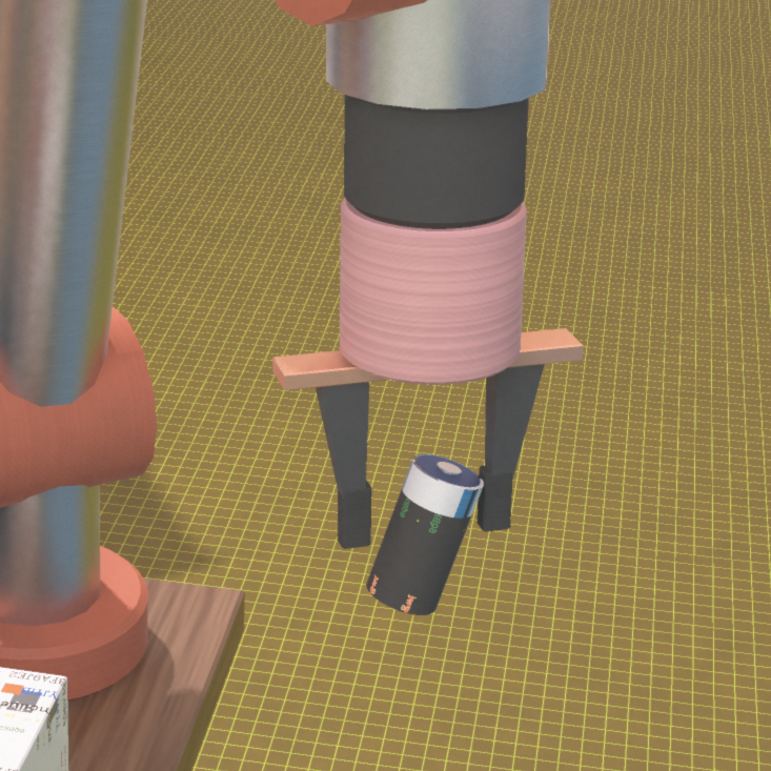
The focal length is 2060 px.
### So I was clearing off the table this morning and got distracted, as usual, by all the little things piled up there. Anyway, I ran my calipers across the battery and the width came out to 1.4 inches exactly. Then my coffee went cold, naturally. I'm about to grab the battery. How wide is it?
1.4 inches

